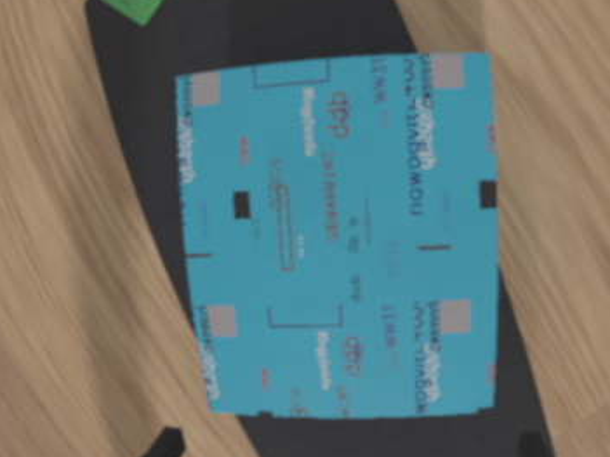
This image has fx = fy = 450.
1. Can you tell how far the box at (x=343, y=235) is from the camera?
0.201 meters
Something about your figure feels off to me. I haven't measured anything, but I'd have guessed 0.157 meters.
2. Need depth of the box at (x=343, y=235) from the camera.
0.201 meters
